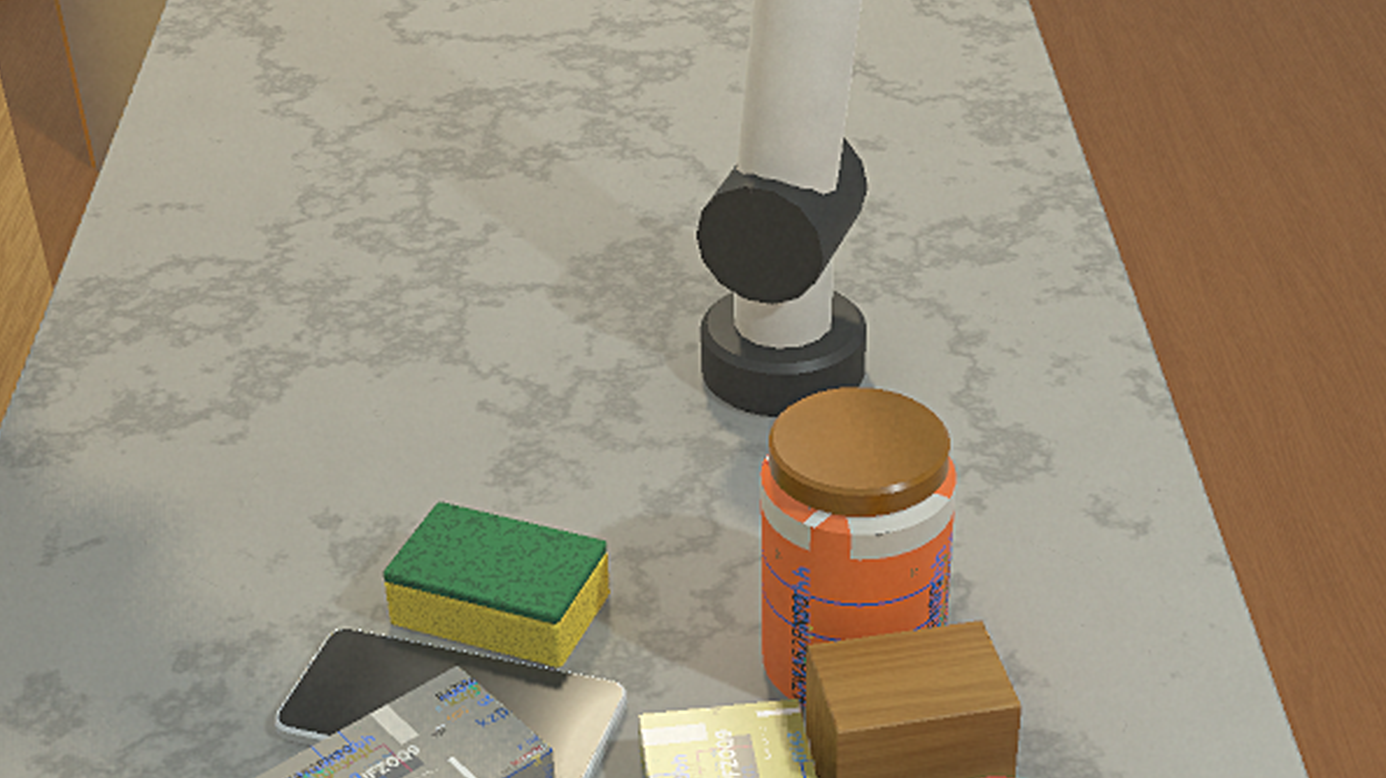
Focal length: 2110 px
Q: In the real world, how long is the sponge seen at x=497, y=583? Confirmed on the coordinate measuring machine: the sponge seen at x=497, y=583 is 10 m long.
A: About 10 centimeters, going by the photo. Is 10 m a typo?
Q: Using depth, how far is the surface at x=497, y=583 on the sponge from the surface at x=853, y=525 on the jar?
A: 18.9 centimeters or so.
